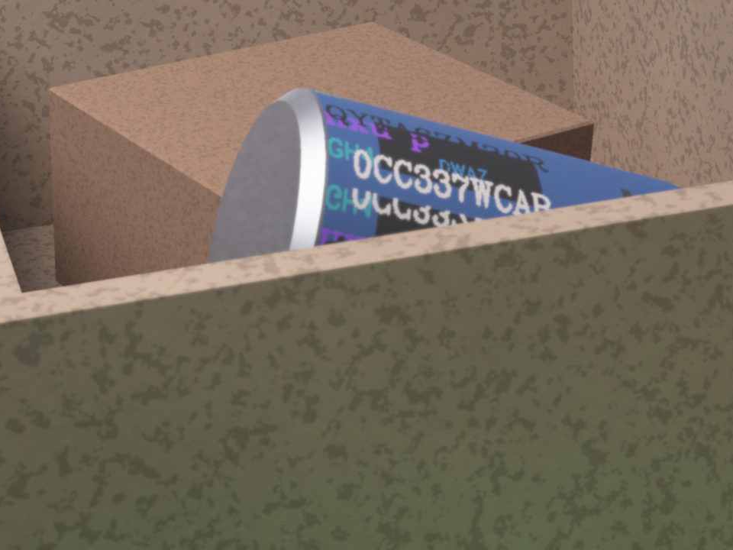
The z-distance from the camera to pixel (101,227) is 57.4 cm.
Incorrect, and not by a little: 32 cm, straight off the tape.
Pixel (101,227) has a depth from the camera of 32 cm.
